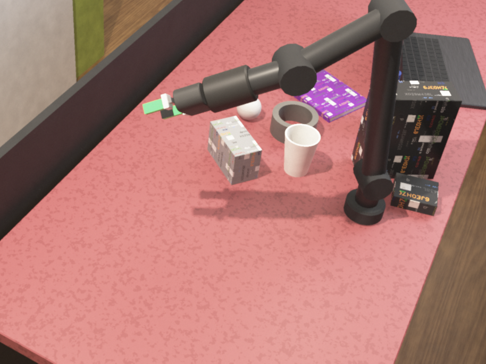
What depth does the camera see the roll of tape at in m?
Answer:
approx. 1.69 metres
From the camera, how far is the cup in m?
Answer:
approx. 1.5 metres
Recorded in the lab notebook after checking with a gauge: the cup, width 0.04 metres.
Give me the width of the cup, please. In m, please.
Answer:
0.04 metres
